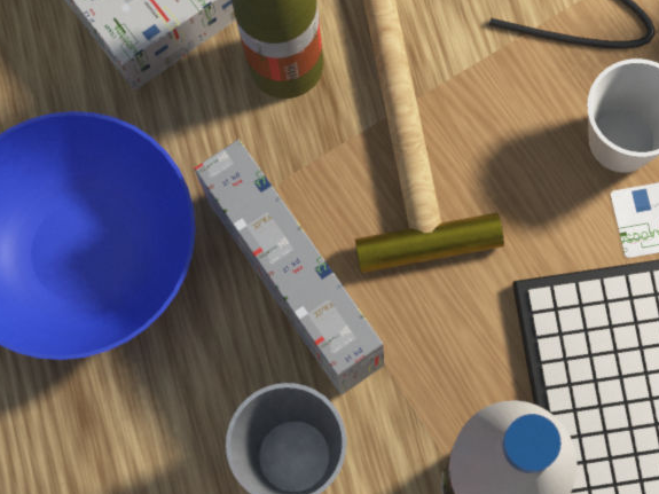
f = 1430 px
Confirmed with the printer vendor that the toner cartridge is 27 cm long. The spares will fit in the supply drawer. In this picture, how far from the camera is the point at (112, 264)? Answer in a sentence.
The z-distance from the camera to the point at (112, 264) is 109.9 cm.
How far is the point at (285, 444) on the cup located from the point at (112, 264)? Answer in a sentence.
The point at (285, 444) on the cup and the point at (112, 264) are 19.1 cm apart.
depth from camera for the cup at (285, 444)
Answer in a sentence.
The camera sees the cup at (285, 444) at a depth of 106.1 cm.
